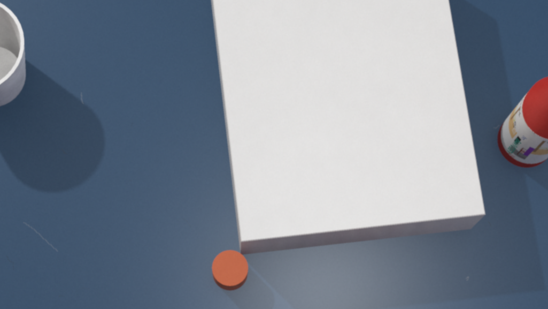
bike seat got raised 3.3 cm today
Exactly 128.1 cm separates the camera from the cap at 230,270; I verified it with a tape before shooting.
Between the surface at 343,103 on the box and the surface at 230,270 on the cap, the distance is 22.6 cm.
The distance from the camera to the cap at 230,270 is 128.1 cm.
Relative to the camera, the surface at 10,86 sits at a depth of 129.6 cm.
